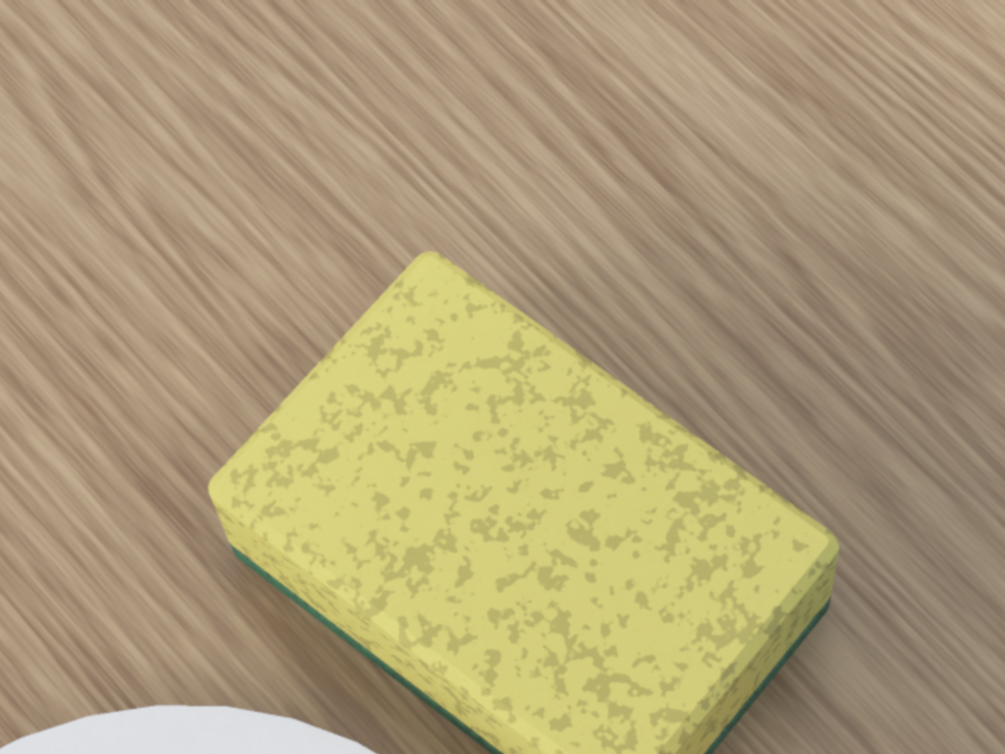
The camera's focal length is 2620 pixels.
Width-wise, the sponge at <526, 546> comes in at 6.8 cm.
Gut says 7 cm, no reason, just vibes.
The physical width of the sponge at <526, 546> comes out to 6.8 cm.
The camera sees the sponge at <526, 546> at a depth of 46.7 cm.
